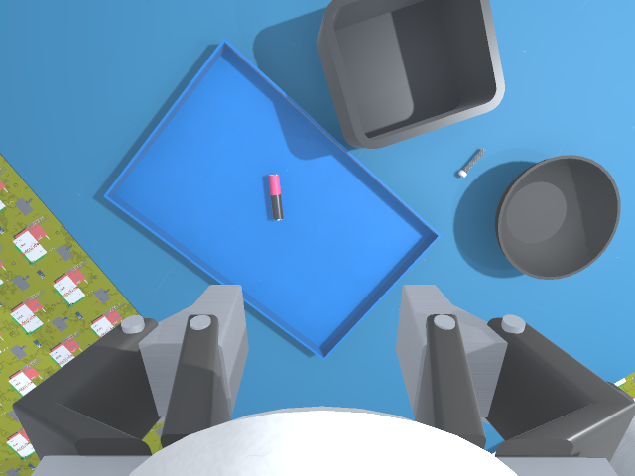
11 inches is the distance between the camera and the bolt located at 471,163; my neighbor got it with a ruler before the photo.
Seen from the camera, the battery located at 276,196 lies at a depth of 10.6 inches.
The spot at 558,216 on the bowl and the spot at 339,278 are 6.9 inches apart.
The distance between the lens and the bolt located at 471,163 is 11 inches.
